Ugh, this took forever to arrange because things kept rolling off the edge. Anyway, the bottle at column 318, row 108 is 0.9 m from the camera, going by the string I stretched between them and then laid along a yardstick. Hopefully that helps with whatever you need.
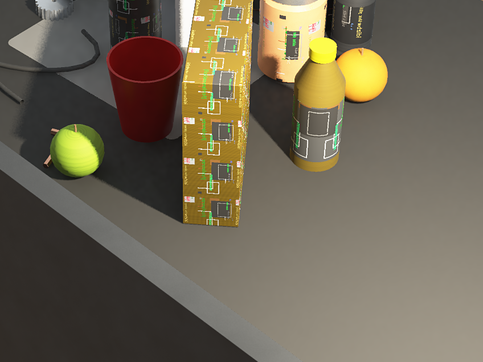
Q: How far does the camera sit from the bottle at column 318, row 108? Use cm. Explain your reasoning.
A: Depth = 90.0 cm, as given
There's nothing to calculate: the depth is 90.0 cm.
